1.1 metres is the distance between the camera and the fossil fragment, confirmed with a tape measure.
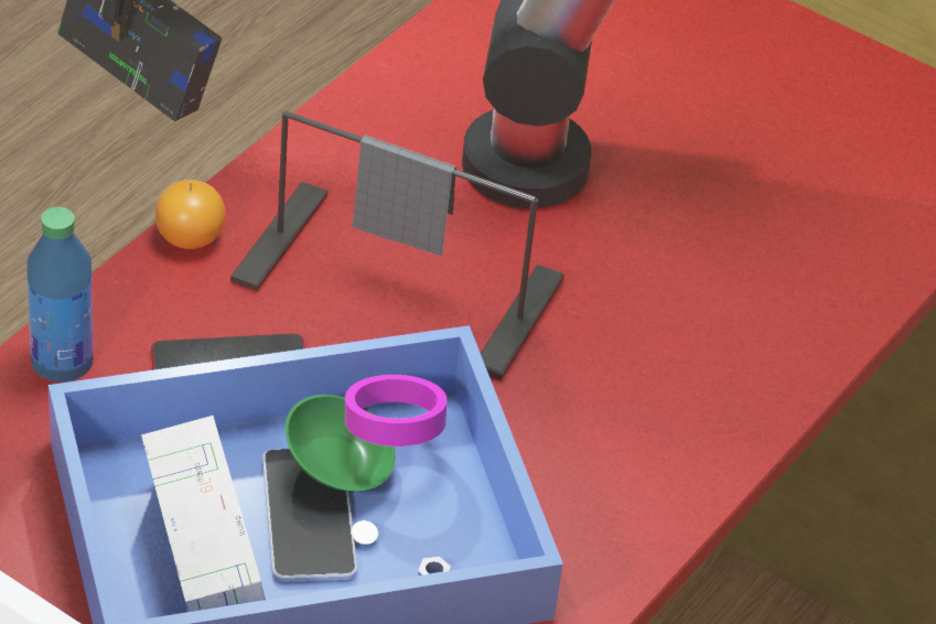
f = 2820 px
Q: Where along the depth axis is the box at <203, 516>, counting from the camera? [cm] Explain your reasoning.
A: Real size ≈ 6.4 cm
Edge pixels: (166, 526), (238, 507)
Apparent size = √((238 - 166)² + (526 - 507)²) = 74 px
Depth = focal length · real size / apparent size = 2820 · 6.4 / 74 = 243.9 cm
